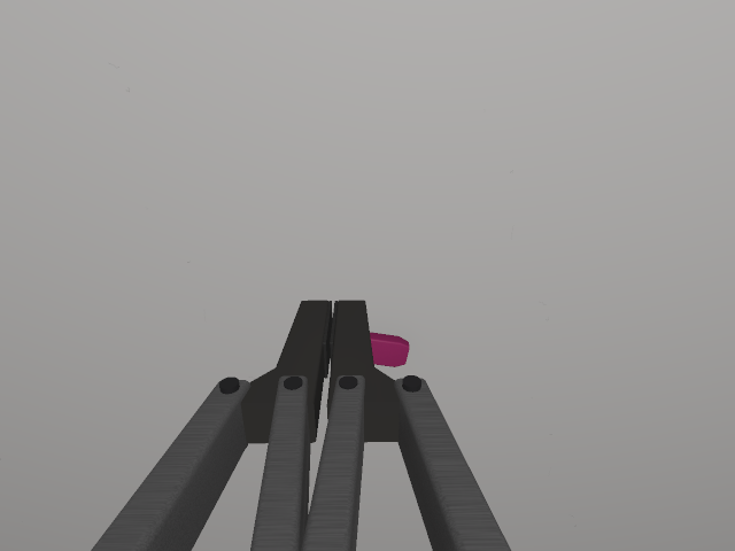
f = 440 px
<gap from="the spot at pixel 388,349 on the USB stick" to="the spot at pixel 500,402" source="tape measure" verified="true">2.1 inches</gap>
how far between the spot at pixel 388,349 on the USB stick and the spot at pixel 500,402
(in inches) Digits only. 2.1
